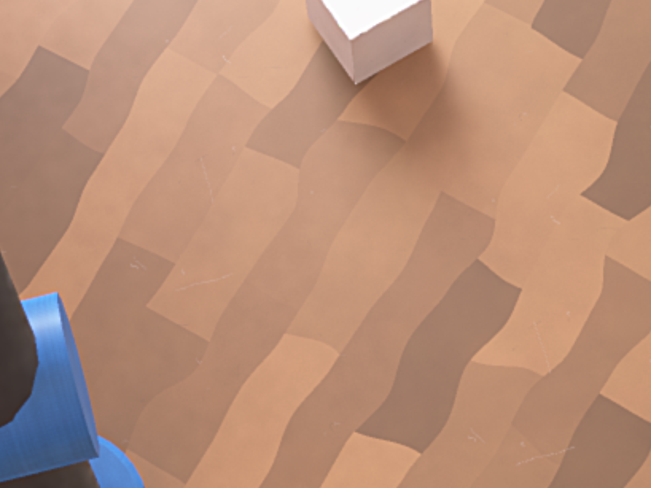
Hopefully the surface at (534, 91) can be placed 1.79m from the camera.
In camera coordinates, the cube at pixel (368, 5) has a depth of 1.36m.
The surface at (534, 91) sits 1.39m from the camera.
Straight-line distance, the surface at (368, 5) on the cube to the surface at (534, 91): 0.1m.
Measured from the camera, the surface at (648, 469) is 1.3m away.
